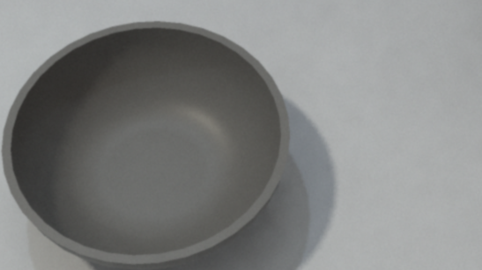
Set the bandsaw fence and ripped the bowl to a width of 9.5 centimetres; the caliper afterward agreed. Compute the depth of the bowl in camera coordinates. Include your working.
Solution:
True size = 9.5 cm (your figure)
Endpoints: (2, 145), (288, 145)
Size in pixels = 288 - 2 = 286 px
Focal length ≈ 840 px
Depth = focal length × true size / size in pixels = 840 × 9.5 / 286 = 27.9 cm
